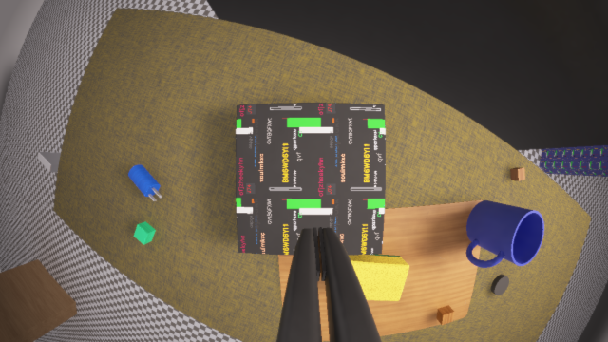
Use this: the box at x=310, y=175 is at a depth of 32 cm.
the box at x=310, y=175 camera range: 32 cm
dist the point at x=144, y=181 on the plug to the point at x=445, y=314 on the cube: 59 cm
